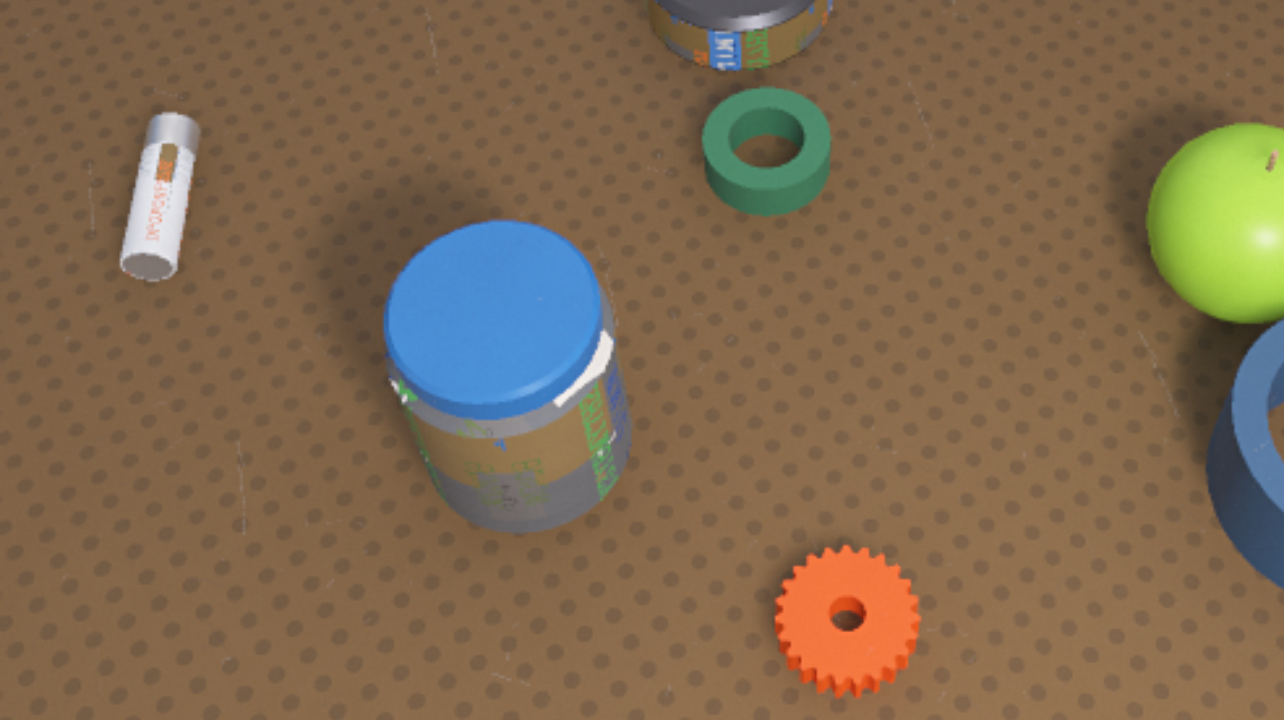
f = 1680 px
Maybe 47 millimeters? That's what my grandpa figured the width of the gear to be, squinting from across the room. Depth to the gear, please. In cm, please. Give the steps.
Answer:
Actual span ≈ 4.9 cm
Edge pixels: (776, 622), (917, 622)
Span in the image = 917 − 776 = 141 px
Distance from the camera = focal length × actual span / span in the image = 1680 × 4.9 / 141 = 58.4 cm
